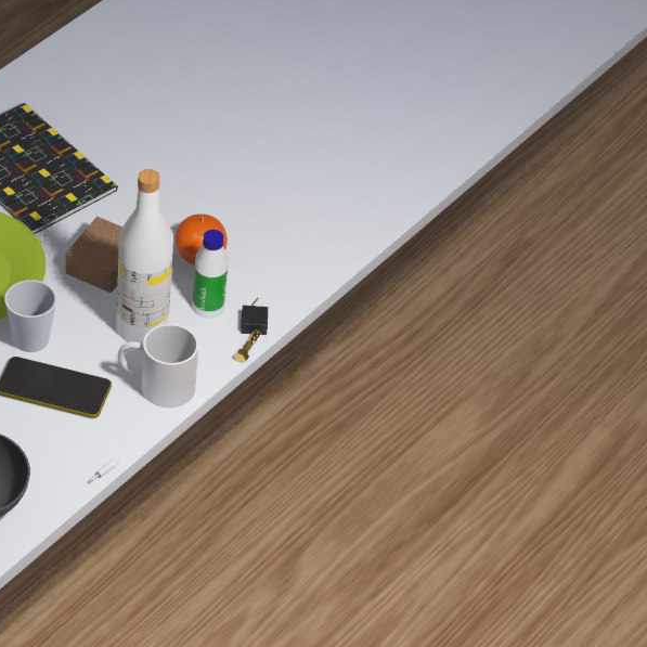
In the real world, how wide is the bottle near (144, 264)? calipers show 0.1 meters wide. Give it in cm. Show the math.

True span = 10.0 cm (your figure)
So the width is 10.0 cm.
